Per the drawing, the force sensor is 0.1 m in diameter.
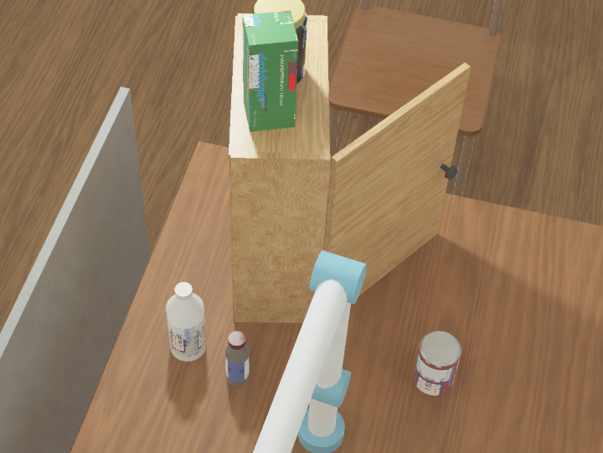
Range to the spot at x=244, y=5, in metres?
4.09
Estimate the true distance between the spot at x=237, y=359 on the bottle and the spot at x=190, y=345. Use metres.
0.11
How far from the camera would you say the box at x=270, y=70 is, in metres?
1.75
